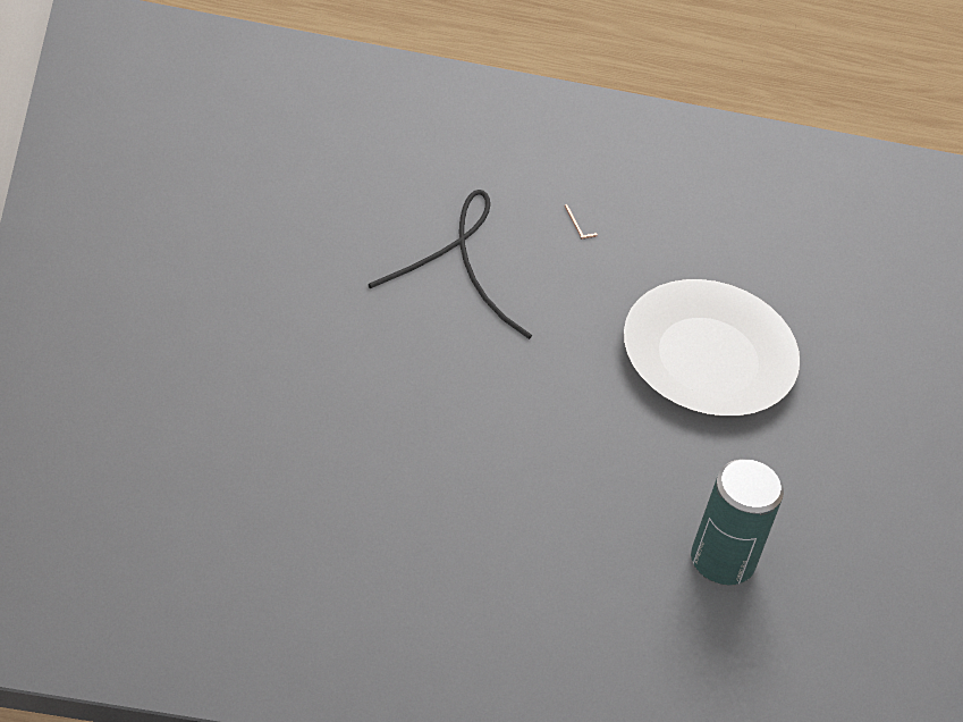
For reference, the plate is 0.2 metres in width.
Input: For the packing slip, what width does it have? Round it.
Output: 0.2 metres
